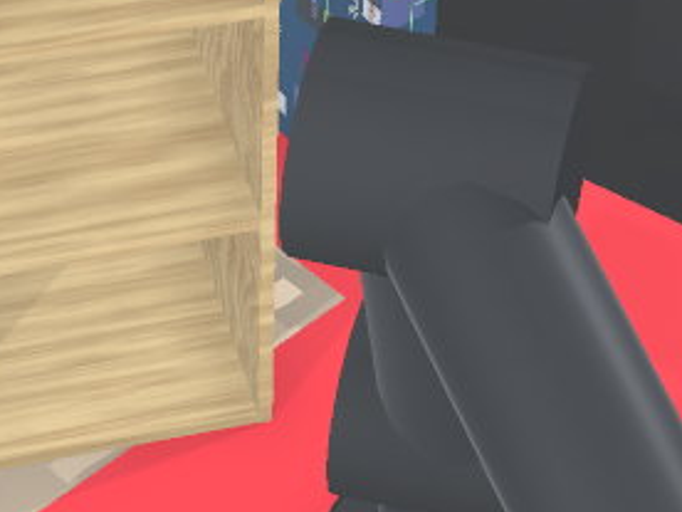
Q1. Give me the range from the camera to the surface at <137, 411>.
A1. 231 cm.

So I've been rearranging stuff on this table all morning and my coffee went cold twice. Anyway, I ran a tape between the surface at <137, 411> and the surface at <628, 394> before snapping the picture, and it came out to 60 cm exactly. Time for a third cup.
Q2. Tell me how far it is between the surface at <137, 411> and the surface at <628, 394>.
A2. 60 cm.

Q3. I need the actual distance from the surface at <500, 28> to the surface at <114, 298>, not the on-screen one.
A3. 45 cm.

